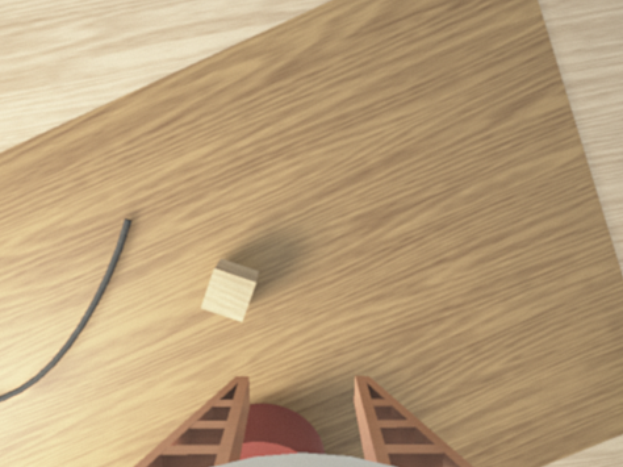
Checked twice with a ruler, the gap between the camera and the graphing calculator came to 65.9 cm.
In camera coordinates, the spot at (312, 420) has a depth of 35 cm.
